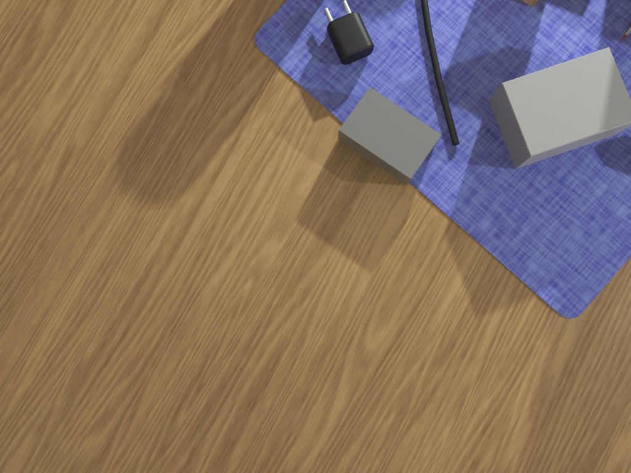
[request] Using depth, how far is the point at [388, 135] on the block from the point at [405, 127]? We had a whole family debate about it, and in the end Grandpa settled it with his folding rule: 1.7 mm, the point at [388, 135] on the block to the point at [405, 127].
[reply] I think there's been a mix-up: it looks like 1.7 centimeters, not 1.7 mm.
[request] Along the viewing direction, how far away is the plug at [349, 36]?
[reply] The camera is 68 centimeters from the plug at [349, 36].
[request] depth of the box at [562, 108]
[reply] 64.6 centimeters.
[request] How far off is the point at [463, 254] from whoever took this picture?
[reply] The point at [463, 254] sits about 68.1 centimeters away.
